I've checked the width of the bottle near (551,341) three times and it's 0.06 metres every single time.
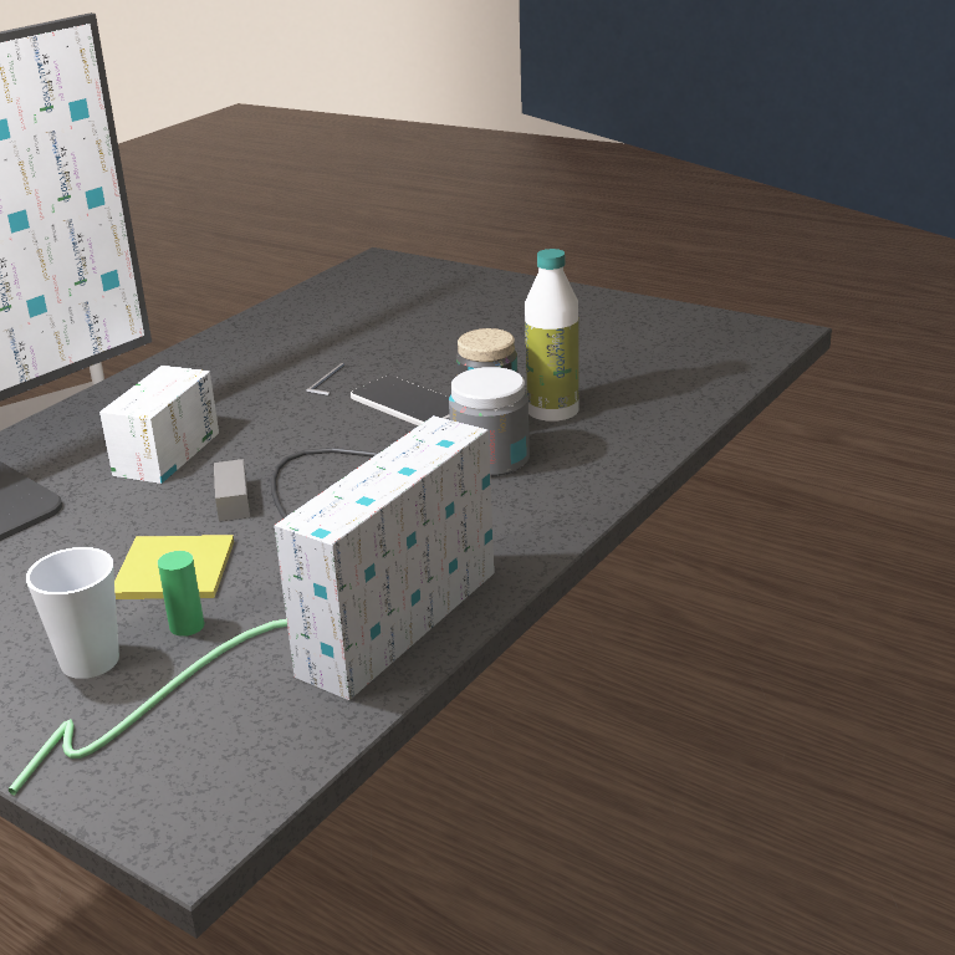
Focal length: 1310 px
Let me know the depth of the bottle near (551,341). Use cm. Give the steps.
Physical size = 6.0 cm, as given
Opposite edges: (526, 335), (577, 335)
Size in the image = 577 - 526 = 51 px
Depth = focal length * physical size / size in the image = 1310 * 6.0 / 51 = 154.1 cm
